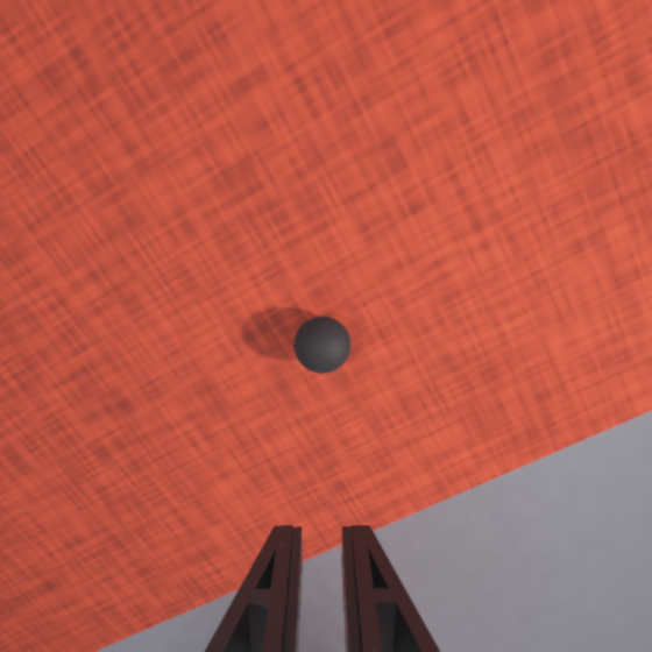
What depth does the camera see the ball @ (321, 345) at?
302 millimeters
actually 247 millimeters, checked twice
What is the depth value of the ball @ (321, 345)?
247 millimeters
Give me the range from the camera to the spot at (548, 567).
1014 millimeters
